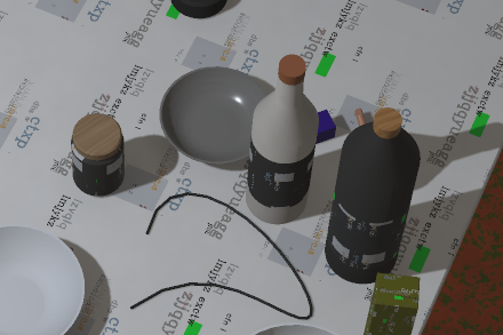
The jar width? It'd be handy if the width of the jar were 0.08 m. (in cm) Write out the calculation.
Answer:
Distance from the camera: about 243.1 cm
Edges: (72, 154), (124, 154)
Size in pixels = 124 - 72 = 52 px
Focal length: about 2030 px
True size = distance from the camera * size in pixels / focal length = 243.1 * 52 / 2030 = 6.2 cm
